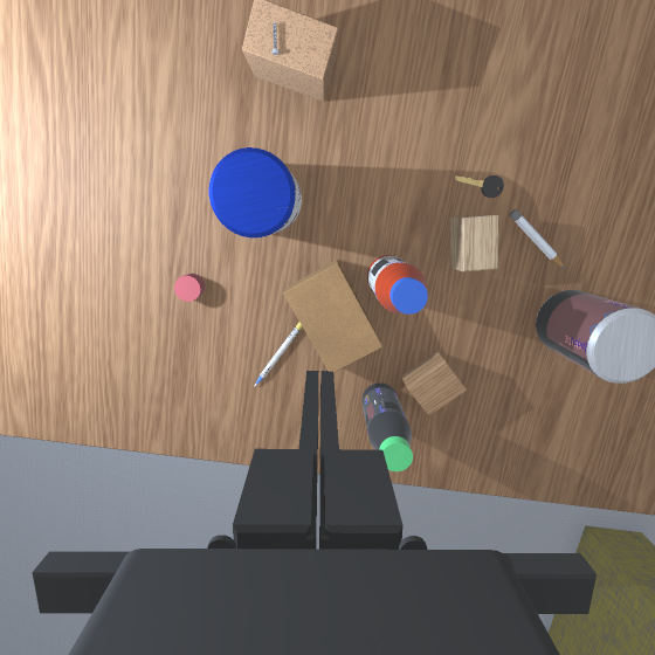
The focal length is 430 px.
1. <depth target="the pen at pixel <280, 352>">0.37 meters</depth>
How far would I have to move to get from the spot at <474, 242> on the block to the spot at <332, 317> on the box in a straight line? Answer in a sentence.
I get 0.121 meters.
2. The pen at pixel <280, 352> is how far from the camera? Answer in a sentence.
The camera is 0.37 meters from the pen at pixel <280, 352>.
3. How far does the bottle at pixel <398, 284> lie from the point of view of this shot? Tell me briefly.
Depth: 0.263 meters.
